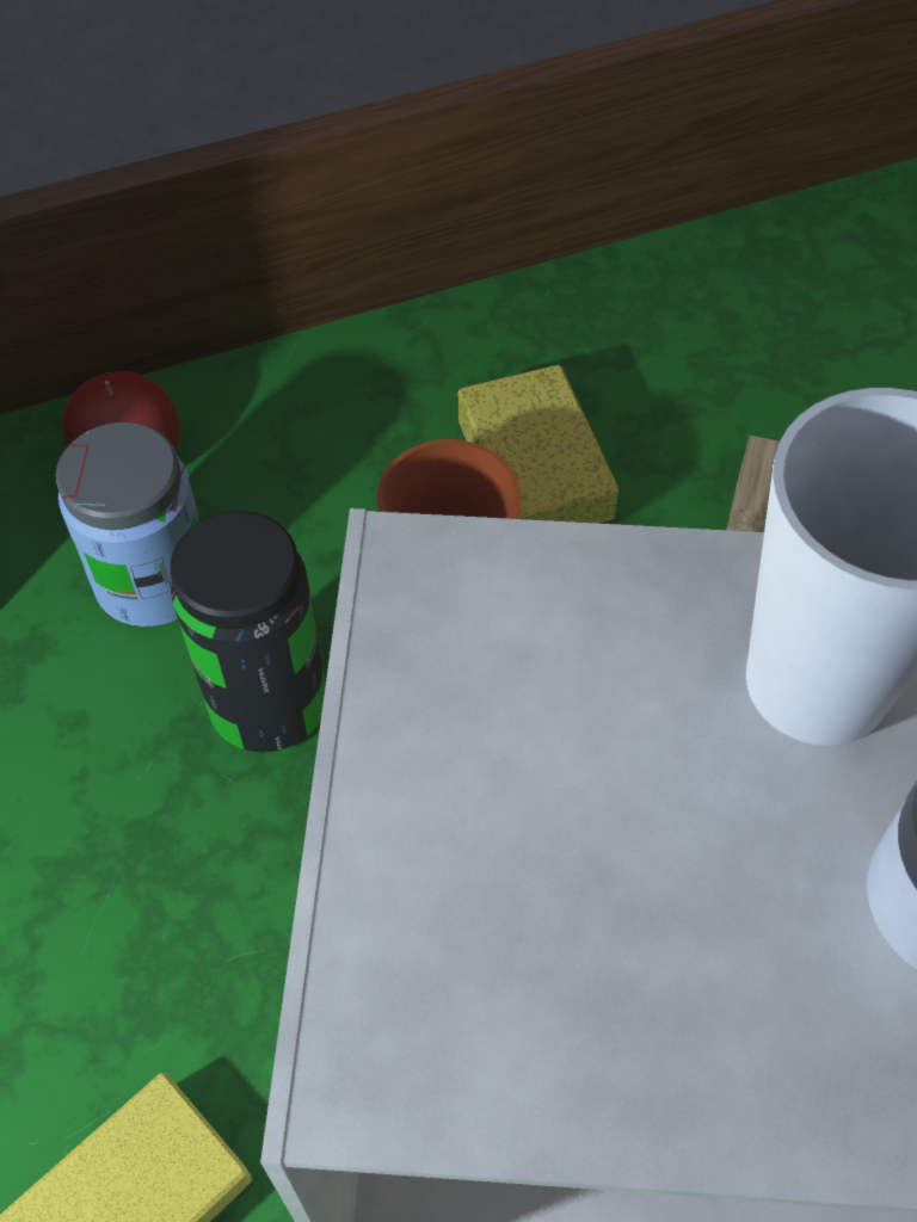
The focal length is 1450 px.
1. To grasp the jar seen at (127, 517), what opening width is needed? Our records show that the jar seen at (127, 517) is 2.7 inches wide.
2.7 inches.
